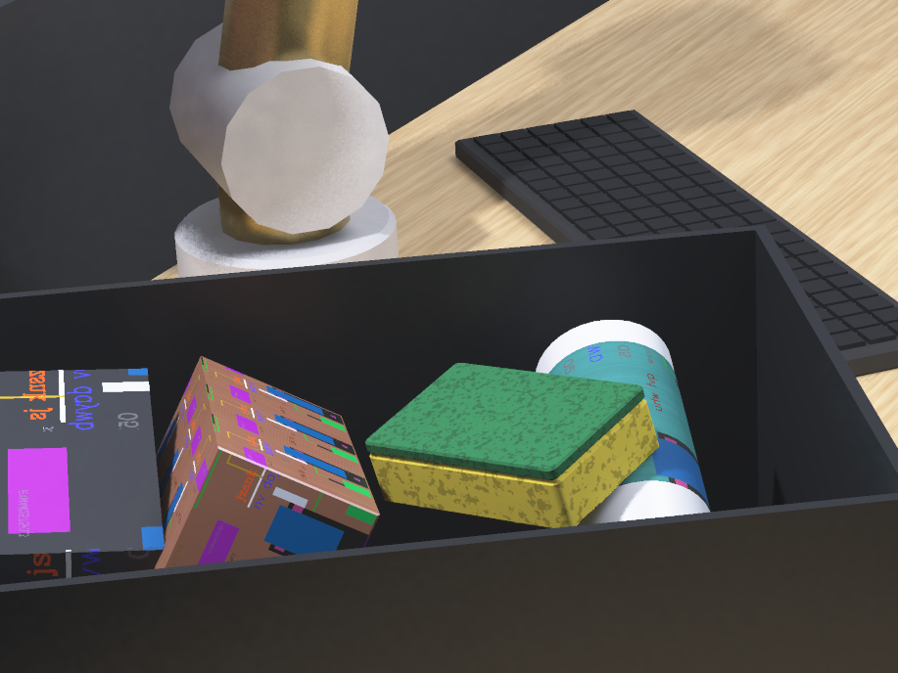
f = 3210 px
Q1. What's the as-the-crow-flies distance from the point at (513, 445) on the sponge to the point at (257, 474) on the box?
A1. The vector from the point at (513, 445) on the sponge to the point at (257, 474) on the box has a length of 0.4 feet.

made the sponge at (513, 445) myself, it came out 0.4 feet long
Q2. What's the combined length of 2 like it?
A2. Going by the figure you gave, it's 0.8 feet.

